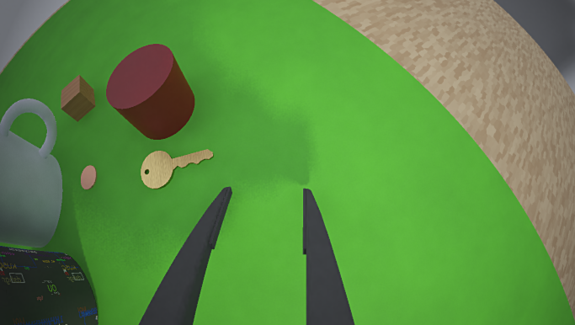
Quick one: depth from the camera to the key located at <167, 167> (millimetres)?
approx. 139mm

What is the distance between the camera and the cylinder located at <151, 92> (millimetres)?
approx. 110mm

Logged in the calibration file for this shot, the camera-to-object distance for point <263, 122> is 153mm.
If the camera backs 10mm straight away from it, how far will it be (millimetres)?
163mm

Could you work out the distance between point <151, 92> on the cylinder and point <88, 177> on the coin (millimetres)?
approx. 97mm

